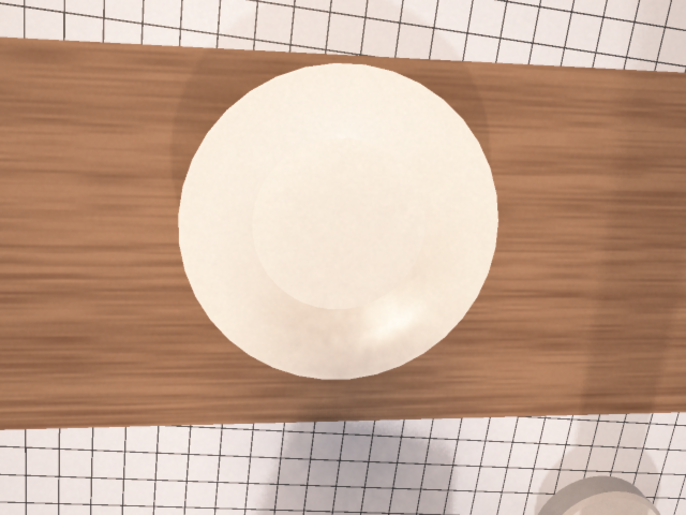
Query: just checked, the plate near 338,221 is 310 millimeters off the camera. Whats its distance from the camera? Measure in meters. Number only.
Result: 0.31
